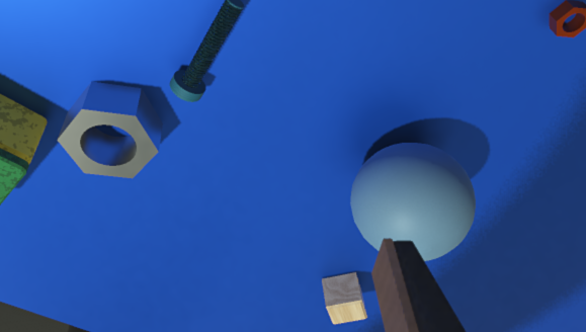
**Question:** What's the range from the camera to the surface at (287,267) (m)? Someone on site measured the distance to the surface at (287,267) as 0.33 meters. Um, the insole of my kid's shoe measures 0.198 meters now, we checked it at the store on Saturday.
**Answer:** 0.33

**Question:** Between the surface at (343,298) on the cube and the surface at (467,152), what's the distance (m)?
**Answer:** 0.122

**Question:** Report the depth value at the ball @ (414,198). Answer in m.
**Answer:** 0.221

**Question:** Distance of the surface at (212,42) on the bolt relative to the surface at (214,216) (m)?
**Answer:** 0.121

